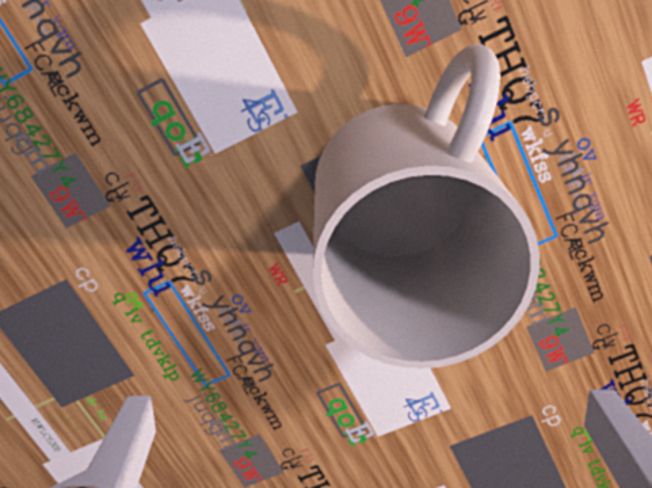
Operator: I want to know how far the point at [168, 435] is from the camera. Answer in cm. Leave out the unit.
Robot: 38.7
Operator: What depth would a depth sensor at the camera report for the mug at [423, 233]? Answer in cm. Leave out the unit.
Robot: 33.3
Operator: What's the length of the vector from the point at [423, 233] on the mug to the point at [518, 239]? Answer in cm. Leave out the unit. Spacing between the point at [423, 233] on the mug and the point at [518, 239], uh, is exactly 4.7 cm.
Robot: 4.7
